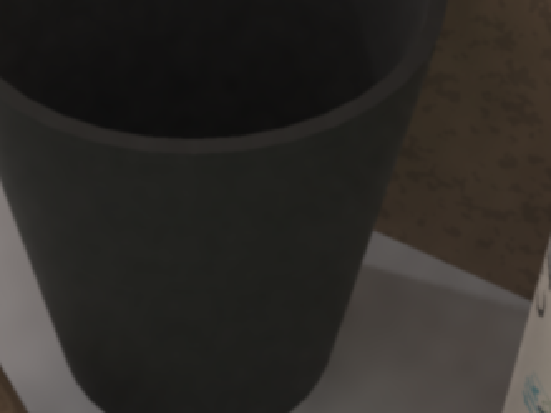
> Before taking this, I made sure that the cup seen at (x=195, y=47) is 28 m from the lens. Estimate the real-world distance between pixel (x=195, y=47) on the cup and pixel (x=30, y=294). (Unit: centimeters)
7 centimeters
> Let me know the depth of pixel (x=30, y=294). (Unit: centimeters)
30 centimeters
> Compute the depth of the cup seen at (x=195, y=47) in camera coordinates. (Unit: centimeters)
It looks closer to 28 centimeters, so I'd double-check that 28 m.
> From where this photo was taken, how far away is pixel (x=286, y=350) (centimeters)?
25 centimeters
